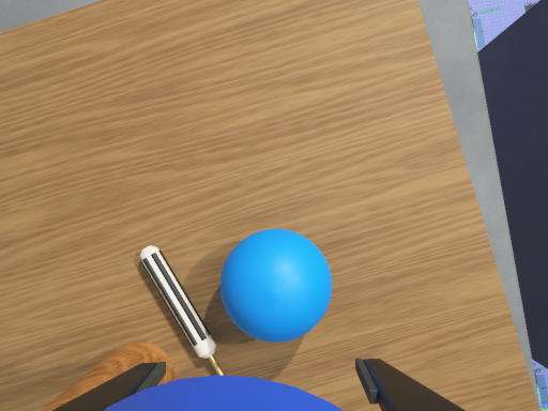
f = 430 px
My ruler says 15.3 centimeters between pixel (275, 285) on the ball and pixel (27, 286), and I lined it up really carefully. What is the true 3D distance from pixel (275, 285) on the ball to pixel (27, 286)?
15.3 centimeters

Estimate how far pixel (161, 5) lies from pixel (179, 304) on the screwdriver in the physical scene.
~16.6 centimeters

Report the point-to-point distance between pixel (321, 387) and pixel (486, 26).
~114.2 centimeters

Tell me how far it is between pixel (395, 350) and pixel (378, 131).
~12.1 centimeters

